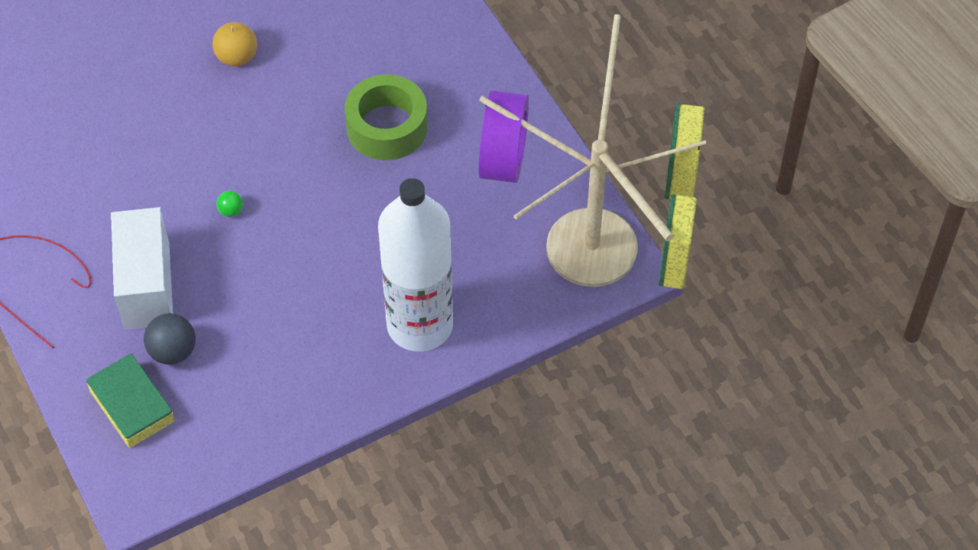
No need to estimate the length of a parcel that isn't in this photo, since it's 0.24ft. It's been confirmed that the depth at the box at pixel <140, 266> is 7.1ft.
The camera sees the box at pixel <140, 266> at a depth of 7.1ft.
